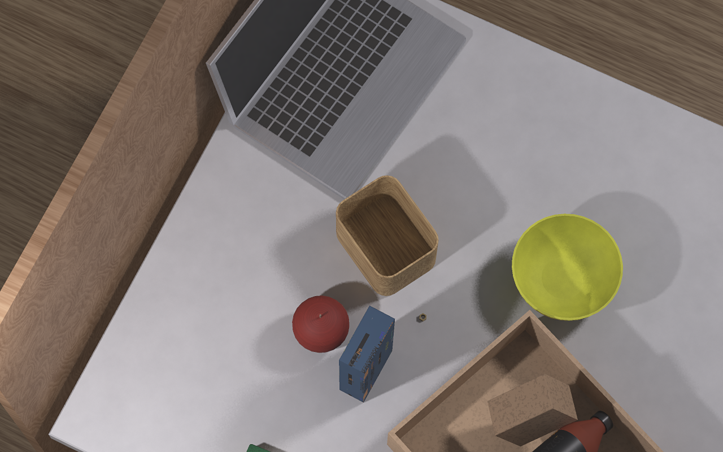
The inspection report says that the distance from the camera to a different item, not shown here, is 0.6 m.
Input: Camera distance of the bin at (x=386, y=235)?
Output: 2.8 m
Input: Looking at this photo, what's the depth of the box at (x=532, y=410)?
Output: 2.6 m
